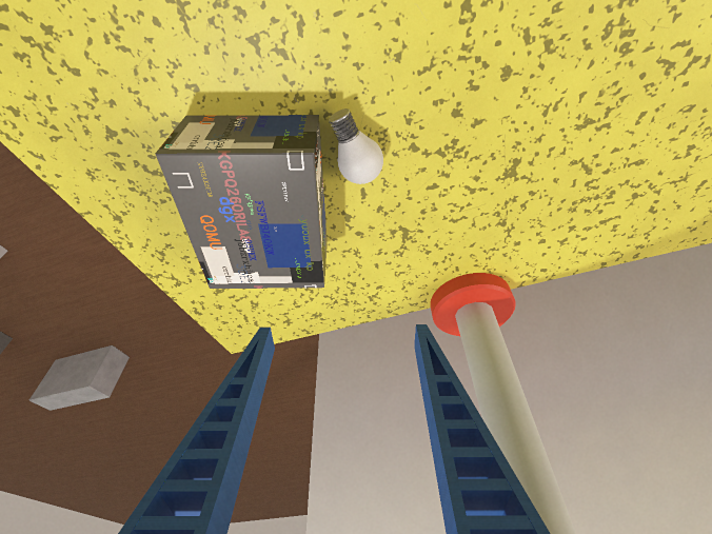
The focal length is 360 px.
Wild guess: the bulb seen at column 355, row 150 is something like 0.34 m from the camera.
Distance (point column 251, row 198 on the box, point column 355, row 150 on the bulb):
0.08 m
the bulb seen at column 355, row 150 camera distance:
0.26 m
